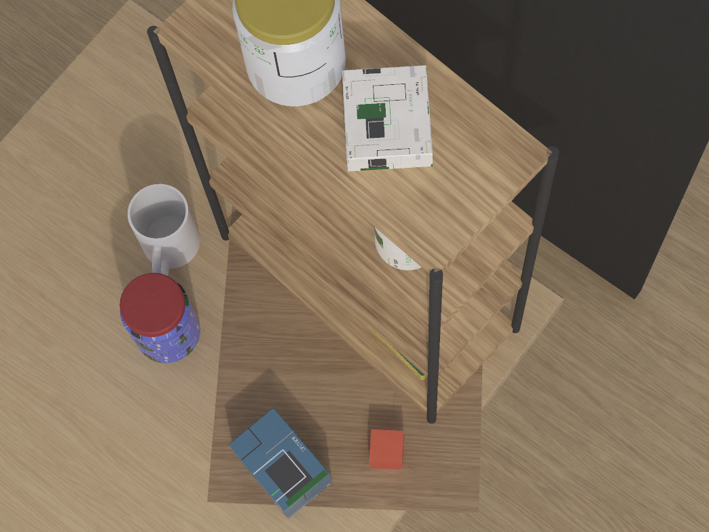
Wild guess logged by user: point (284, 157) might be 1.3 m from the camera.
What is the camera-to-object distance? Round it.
1.5 m
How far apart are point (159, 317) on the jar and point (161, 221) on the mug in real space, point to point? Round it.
0.2 m
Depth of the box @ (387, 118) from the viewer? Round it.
1.3 m
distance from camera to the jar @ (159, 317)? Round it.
1.7 m
